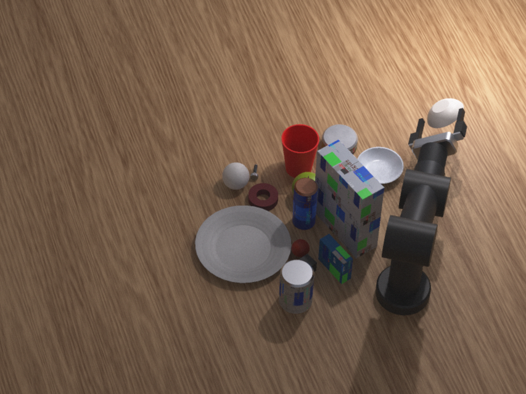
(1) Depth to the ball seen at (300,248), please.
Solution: 3.69 m
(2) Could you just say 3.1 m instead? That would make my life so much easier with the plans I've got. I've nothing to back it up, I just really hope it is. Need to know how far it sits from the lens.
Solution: 3.69 m
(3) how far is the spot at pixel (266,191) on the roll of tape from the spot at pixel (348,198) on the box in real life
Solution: 0.28 m
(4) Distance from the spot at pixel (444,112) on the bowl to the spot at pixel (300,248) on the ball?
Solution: 0.48 m
